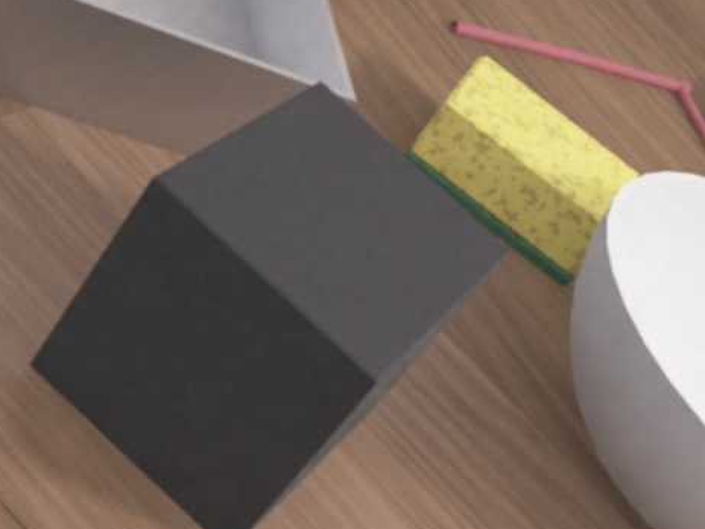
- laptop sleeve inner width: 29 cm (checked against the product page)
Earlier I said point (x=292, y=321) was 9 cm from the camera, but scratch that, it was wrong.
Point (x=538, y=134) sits 70 cm from the camera.
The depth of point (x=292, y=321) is 44 cm.
